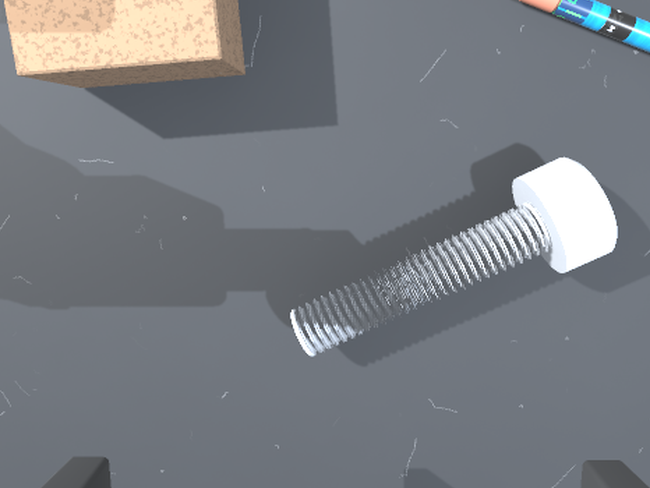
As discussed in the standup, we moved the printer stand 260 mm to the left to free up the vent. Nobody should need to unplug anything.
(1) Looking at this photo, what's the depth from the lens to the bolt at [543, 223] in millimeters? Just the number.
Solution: 182
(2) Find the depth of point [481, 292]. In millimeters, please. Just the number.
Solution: 217
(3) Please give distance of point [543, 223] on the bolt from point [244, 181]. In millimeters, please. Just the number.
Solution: 112
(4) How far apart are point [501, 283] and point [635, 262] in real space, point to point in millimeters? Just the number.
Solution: 54
